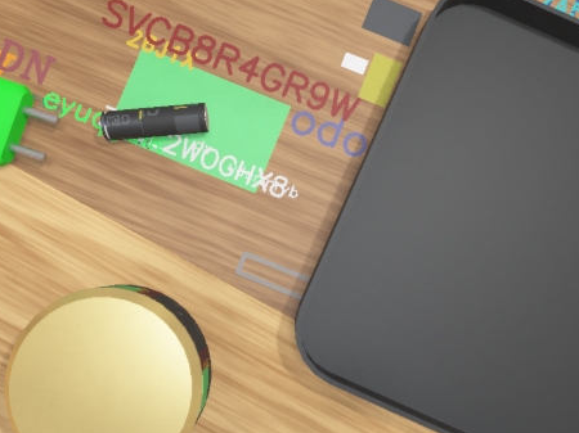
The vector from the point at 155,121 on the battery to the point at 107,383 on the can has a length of 12.1 cm.
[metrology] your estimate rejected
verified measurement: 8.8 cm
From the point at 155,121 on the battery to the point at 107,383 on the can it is 8.8 cm.
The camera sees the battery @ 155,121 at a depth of 17.7 cm.
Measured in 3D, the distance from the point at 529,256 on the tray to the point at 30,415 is 17.4 cm.
